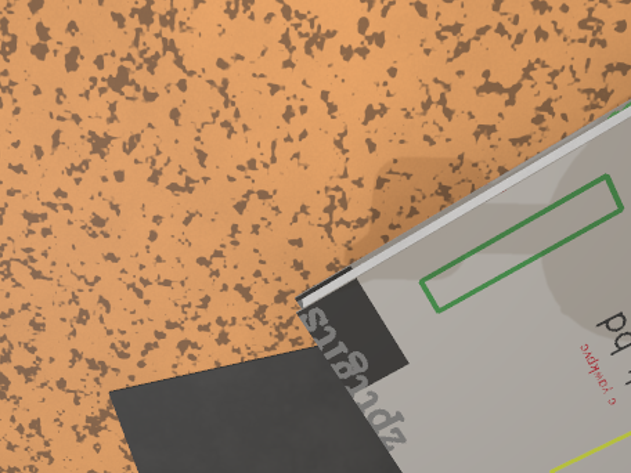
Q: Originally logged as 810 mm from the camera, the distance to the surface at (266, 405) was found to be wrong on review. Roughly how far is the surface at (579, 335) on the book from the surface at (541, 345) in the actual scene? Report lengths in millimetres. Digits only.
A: 11
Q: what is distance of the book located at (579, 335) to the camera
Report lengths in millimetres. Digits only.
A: 169
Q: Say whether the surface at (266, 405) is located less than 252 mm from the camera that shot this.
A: yes
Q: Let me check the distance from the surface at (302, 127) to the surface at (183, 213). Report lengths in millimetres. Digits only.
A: 45
